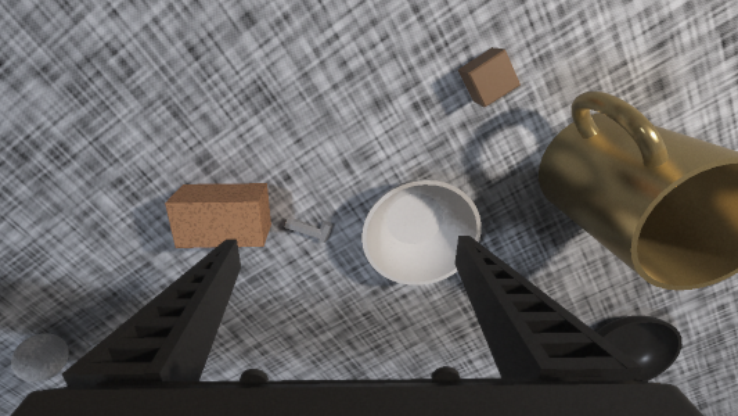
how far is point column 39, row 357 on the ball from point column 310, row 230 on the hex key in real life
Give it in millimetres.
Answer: 252 mm.
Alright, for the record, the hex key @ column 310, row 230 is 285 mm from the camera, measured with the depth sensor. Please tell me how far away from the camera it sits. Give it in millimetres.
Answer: 285 mm.
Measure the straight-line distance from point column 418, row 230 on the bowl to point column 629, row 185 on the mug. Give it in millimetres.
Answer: 133 mm.
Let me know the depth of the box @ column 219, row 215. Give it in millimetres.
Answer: 244 mm.
